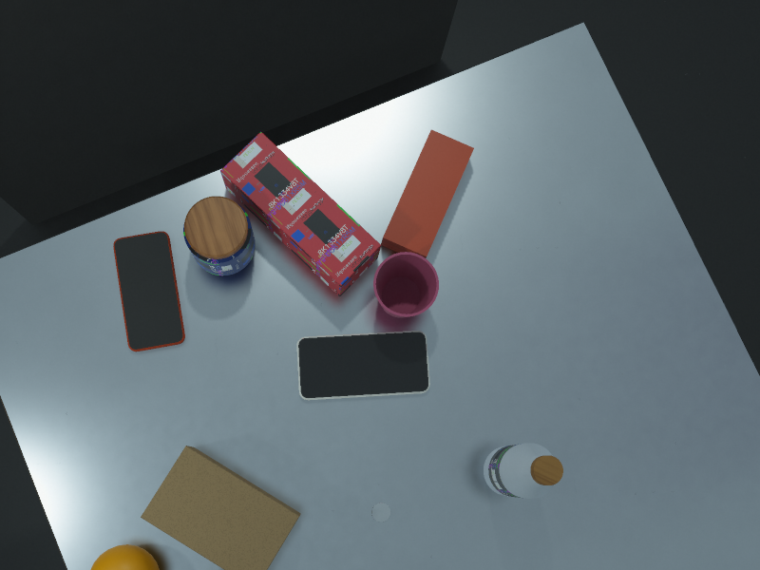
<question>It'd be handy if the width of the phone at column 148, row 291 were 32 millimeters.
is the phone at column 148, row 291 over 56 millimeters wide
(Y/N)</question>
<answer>Y</answer>
